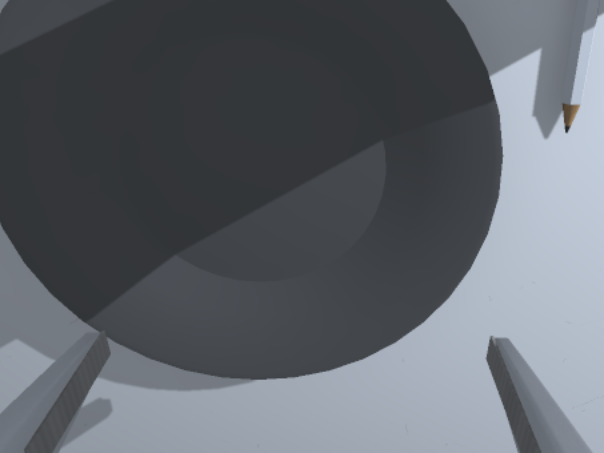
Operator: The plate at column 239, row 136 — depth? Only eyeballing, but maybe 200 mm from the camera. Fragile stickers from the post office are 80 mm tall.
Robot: ~183 mm
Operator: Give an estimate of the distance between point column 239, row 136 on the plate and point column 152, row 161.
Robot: ~34 mm
